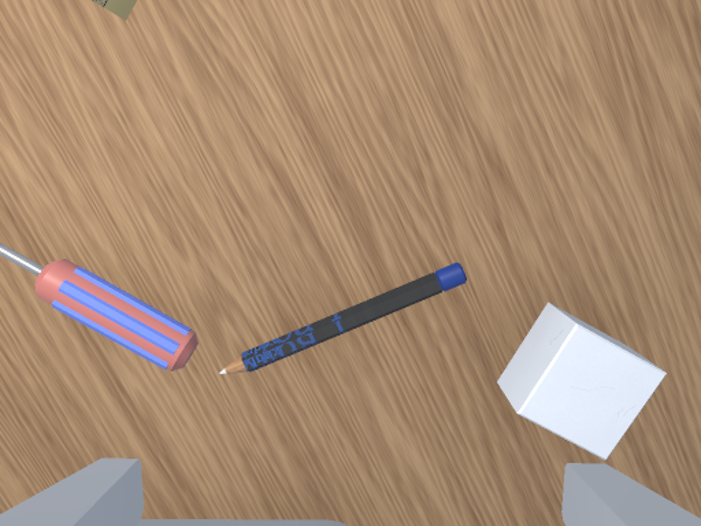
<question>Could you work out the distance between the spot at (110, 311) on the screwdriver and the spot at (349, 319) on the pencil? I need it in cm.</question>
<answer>roughly 9.1 cm</answer>
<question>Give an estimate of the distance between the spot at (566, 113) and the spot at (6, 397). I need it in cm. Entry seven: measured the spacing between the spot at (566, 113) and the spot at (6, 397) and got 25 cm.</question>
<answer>25 cm</answer>
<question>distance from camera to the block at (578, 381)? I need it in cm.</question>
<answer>roughly 19 cm</answer>
